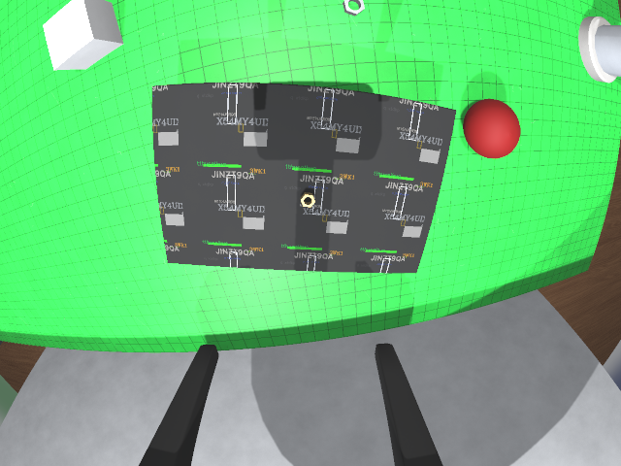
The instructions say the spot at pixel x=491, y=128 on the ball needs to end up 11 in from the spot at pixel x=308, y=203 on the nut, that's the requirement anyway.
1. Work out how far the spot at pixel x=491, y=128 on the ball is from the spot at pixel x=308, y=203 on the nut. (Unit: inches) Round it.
~7 in
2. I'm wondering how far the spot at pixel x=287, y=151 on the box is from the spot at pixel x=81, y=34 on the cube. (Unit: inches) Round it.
~8 in
